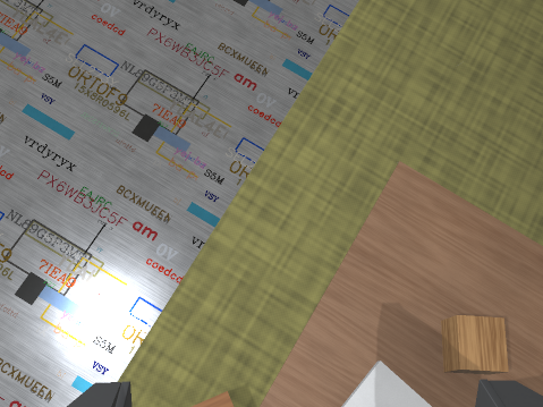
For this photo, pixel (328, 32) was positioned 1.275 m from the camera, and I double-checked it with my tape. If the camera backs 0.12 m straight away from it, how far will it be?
1.395 m

